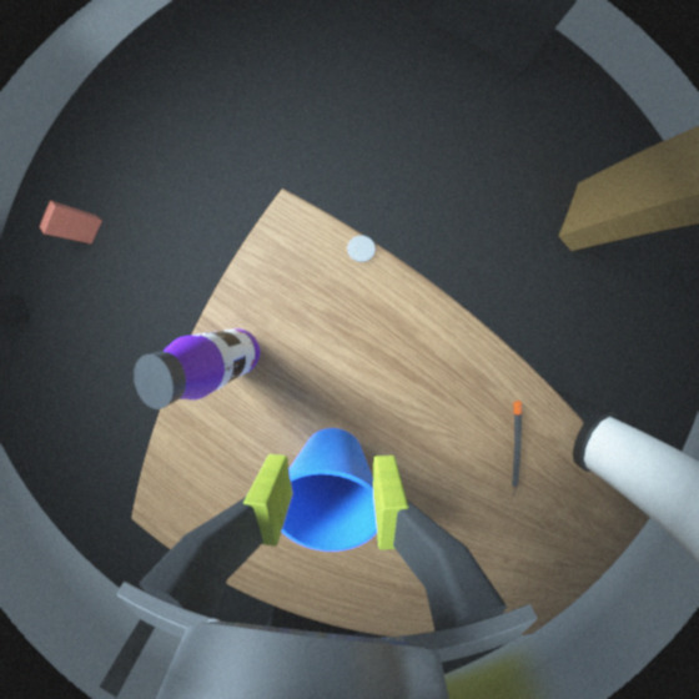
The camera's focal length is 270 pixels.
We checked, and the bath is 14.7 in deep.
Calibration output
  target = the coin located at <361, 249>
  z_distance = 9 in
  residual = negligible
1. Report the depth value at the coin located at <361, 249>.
9 in.
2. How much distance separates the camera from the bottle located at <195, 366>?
About 5.5 in.
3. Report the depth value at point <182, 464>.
About 10.2 in.
